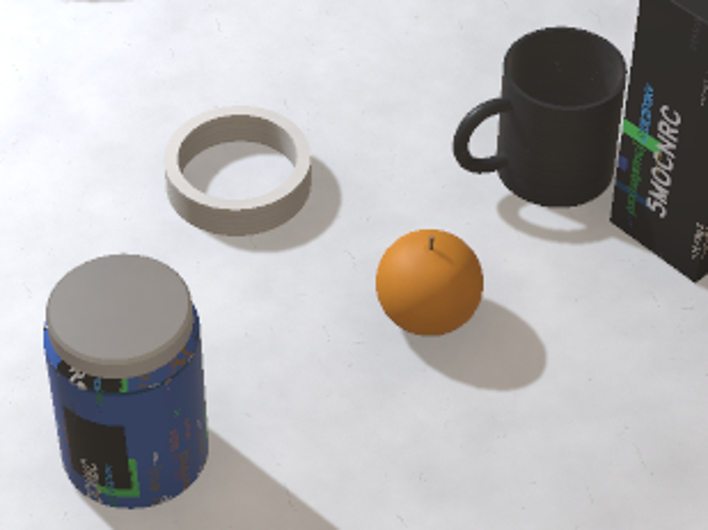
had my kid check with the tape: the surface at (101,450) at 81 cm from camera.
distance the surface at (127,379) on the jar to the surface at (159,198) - 19 cm
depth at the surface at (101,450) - 81 cm
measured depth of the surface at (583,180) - 95 cm
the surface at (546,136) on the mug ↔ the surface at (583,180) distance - 3 cm
